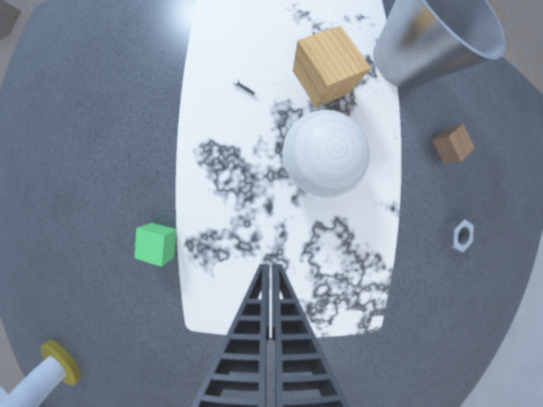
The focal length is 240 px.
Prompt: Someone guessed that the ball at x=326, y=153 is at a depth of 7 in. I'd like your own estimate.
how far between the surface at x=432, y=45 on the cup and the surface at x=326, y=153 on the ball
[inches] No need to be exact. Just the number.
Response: 4

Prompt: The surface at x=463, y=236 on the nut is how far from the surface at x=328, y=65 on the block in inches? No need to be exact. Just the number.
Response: 9

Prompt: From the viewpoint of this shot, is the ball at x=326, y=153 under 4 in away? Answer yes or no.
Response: No.

